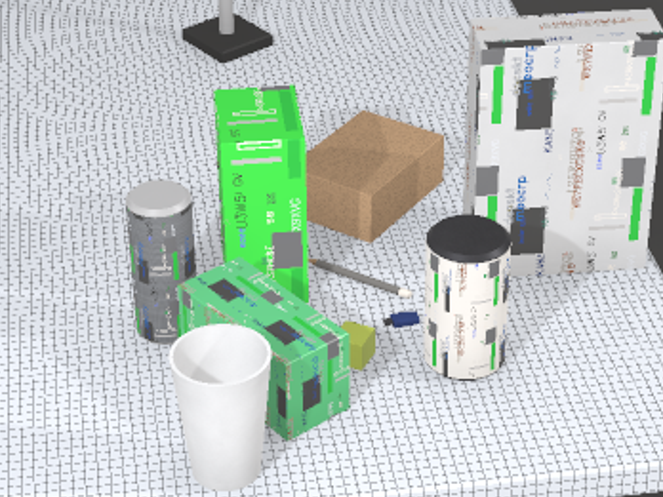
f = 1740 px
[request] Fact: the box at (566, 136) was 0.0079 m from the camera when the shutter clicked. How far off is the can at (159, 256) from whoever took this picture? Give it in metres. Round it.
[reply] 1.4 m from the camera.
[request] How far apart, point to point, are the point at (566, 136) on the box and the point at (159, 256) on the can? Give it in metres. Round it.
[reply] 0.4 m
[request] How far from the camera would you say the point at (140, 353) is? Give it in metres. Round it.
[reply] Estimated at 1.4 m.
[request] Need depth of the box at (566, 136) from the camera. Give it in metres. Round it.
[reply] It looks closer to 1.5 m, so I'd double-check that 0.0079 m.
